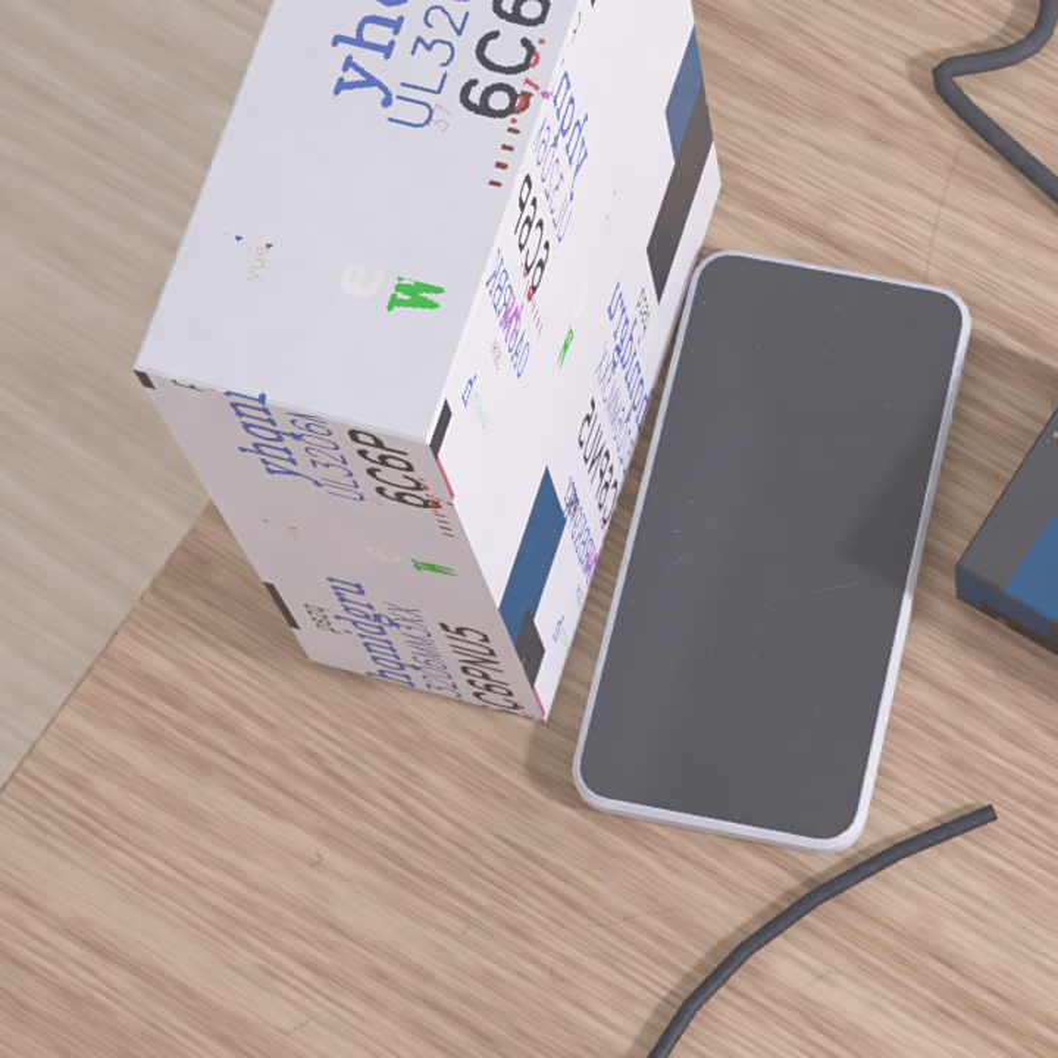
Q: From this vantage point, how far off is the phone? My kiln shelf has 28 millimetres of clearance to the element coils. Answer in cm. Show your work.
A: True size ≈ 7.4 cm
Edges: (632, 519), (915, 580)
Apparent size = √((915 - 632)² + (580 - 519)²) = 289 px
Focal length ≈ 3450 px
Depth = focal length × true size / apparent size = 3450 × 7.4 / 289 = 88.3 cm
